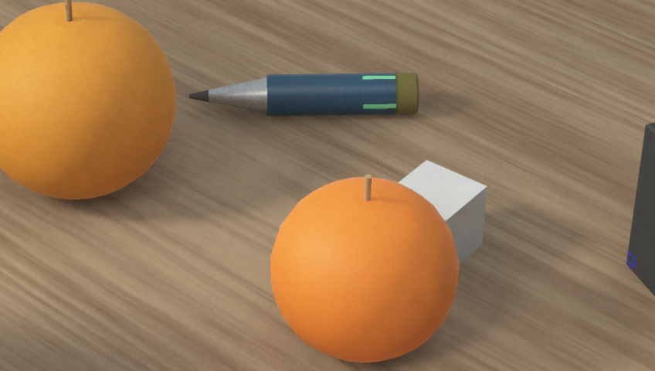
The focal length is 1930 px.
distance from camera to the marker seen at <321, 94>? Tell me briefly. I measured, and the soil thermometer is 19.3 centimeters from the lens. Maybe 84.1 centimeters.
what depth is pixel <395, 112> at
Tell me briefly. Estimated at 84.8 centimeters.
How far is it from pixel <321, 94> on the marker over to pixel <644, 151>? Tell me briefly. Just about 16.4 centimeters.
